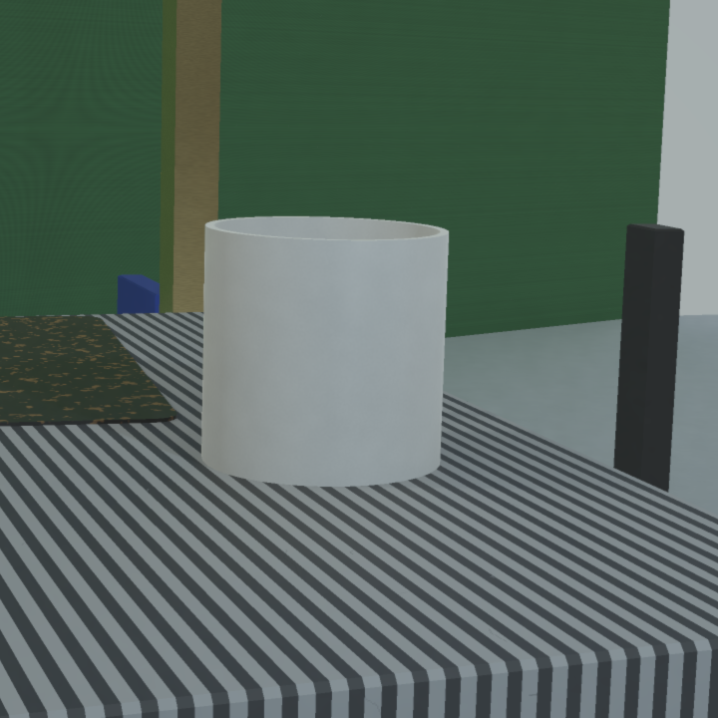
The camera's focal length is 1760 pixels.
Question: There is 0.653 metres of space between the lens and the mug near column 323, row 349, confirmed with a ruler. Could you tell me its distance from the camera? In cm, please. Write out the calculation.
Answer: Distance from the camera = 65.3 cm (as stated)
There's nothing to calculate: the depth is 65.3 cm.
